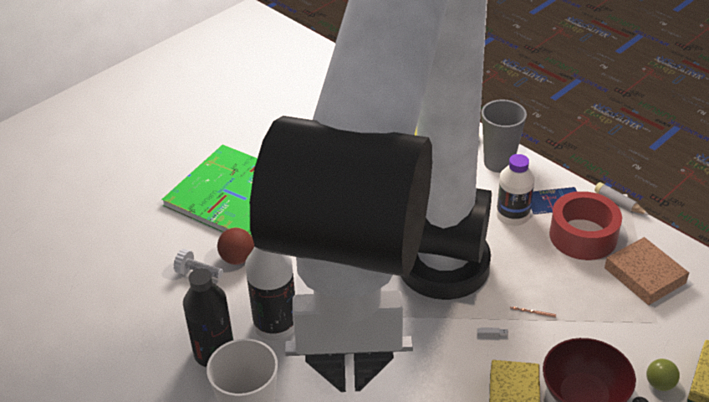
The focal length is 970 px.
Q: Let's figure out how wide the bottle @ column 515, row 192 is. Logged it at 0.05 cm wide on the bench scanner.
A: Roughly 0.05 m. The 0.05 cm figure must have the wrong number or unit.
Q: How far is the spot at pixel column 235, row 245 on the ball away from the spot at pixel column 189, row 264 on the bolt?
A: 0.08 m
